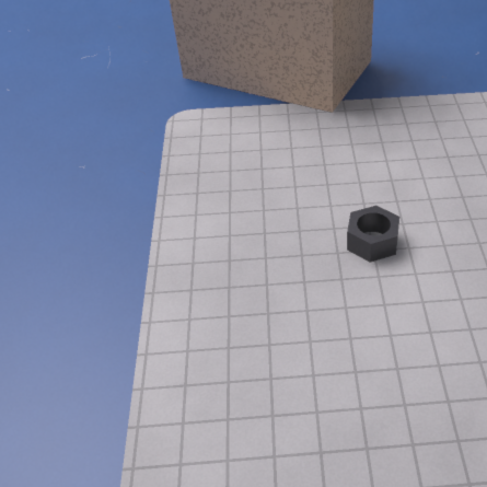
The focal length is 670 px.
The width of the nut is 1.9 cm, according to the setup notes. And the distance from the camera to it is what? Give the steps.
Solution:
Physical size: about 1.9 cm, as given
Opposite edges: (347, 231), (397, 236)
Size in pixels = sqrt((397 - 347)^2 + (236 - 231)^2) = 50 px
Depth = focal length * physical size / size in pixels = 670 * 1.9 / 50 = 25.5 cm
